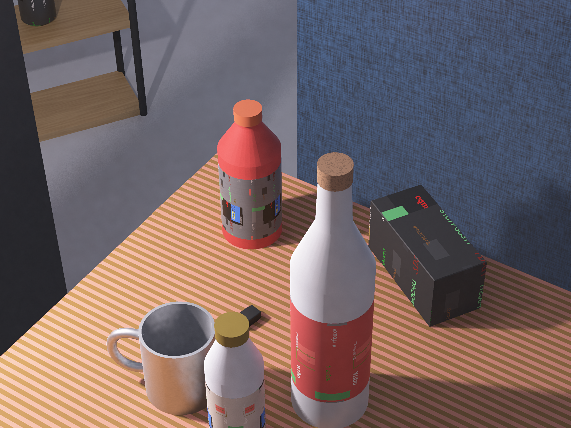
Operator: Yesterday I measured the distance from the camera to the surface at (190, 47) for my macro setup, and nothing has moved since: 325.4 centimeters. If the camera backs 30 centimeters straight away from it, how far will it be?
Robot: 355.4 centimeters
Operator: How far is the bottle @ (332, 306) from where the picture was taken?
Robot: 120.5 centimeters
